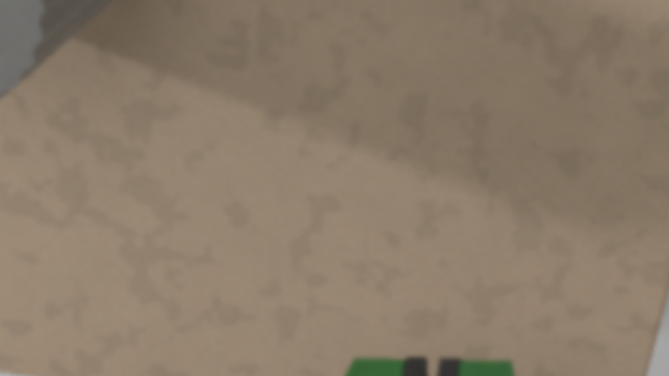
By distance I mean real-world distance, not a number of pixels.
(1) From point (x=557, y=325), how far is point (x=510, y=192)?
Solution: Somewhere around 18 mm.
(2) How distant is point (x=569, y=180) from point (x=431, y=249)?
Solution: My estimate is 17 mm.
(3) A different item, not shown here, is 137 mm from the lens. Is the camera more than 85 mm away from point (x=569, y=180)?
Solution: Yep
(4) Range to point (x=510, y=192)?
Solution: It's roughly 106 mm from the lens.
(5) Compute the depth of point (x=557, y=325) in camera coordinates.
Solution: Roughly 114 mm.
